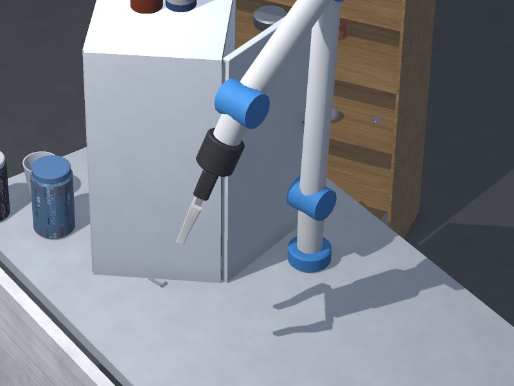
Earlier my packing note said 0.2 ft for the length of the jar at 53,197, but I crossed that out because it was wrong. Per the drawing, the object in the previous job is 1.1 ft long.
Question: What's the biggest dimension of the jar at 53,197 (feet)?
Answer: It's about 0.5 ft long.

